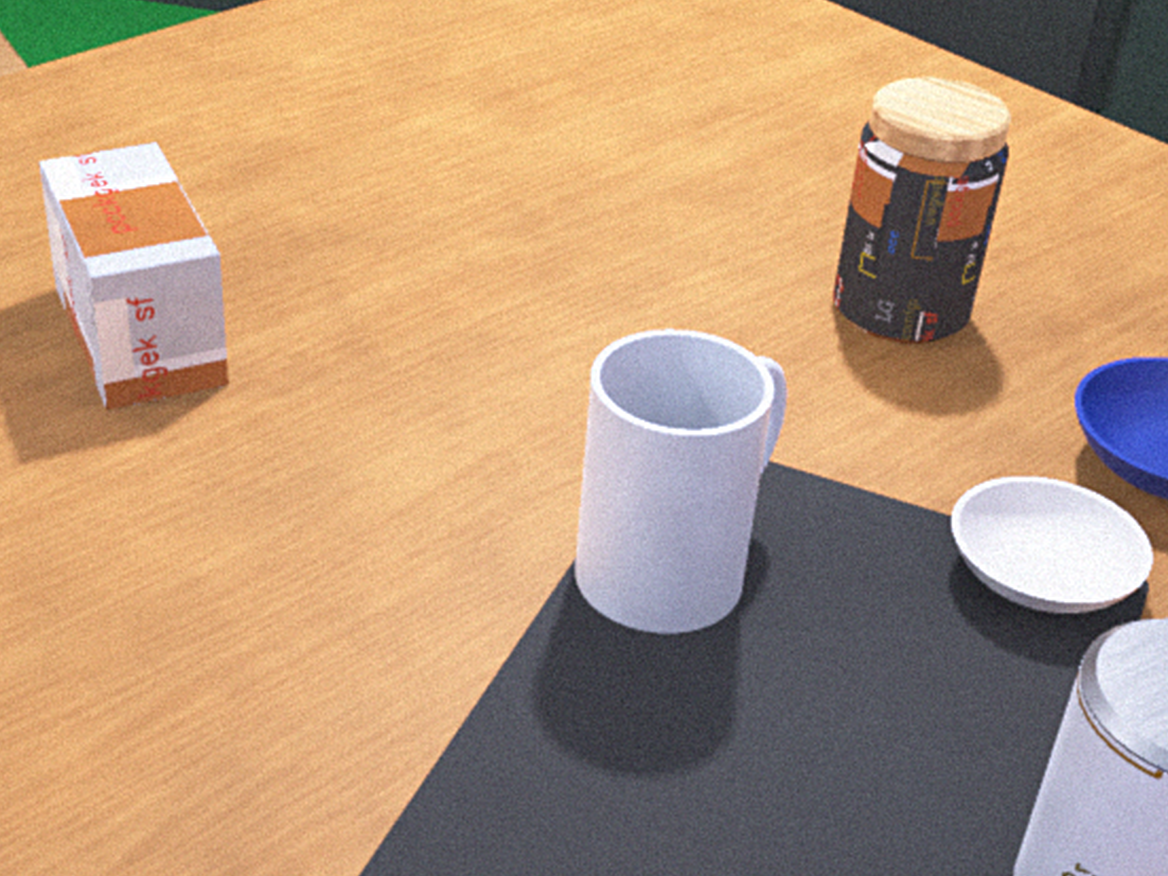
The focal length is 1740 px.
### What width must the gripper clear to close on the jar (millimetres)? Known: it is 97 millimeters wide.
97 millimeters.

